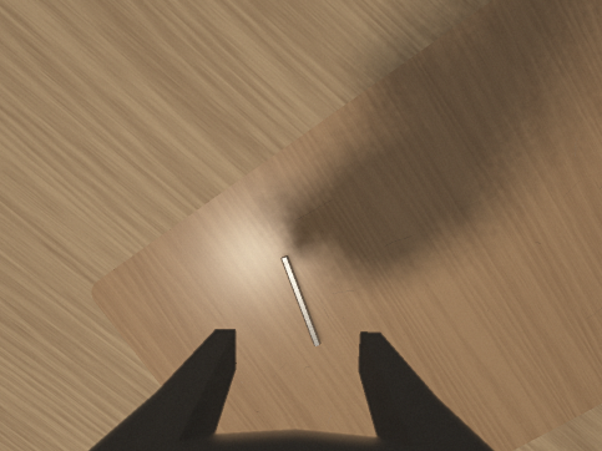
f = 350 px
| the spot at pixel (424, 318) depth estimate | 0.224 m. |
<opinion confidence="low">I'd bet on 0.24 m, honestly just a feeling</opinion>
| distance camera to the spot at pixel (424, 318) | 0.224 m. |
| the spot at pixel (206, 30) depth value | 0.21 m. |
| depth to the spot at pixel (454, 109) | 0.21 m. |
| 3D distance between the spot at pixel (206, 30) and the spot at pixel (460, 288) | 0.217 m. |
